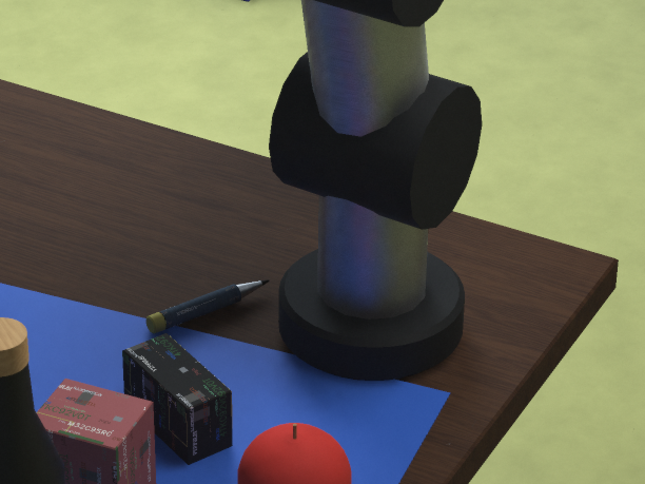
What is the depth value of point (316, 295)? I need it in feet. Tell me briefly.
5.2 ft, roughly.

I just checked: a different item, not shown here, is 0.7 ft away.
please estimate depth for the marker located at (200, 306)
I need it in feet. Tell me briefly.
The camera is 5.3 ft from the marker located at (200, 306).

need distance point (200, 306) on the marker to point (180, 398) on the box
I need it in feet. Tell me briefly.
I'd say 0.5 ft.

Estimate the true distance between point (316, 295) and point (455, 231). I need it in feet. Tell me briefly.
Looks like 0.6 ft.

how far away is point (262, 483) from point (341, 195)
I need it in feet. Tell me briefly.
I get 0.7 ft.

